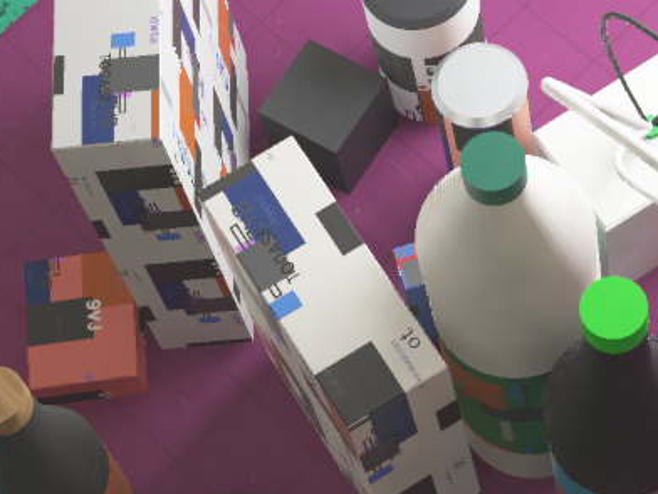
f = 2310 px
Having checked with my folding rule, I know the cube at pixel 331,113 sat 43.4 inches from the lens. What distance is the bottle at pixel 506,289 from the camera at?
34.7 inches
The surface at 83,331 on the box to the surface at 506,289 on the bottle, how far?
11.3 inches
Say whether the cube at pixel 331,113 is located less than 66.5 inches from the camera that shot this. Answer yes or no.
yes
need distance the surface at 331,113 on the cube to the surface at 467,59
3.8 inches
